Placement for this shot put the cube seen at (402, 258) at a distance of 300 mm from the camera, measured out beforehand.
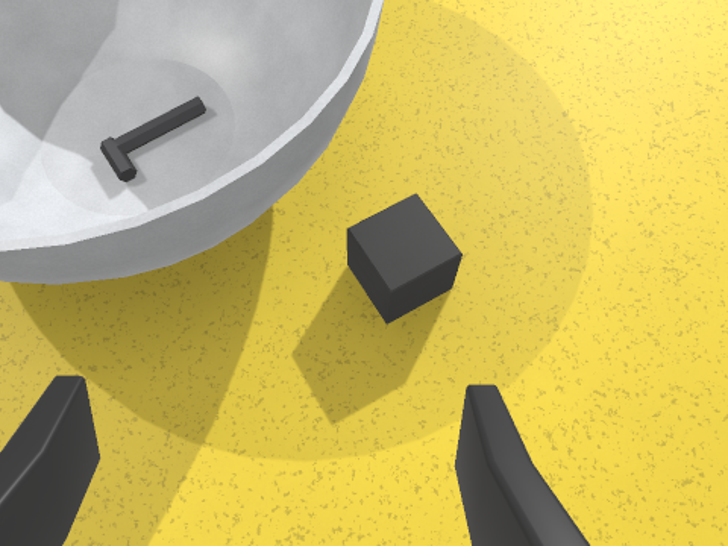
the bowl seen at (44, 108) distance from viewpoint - 374 mm.
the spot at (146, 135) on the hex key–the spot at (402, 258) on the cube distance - 162 mm.
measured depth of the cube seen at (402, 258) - 300 mm.
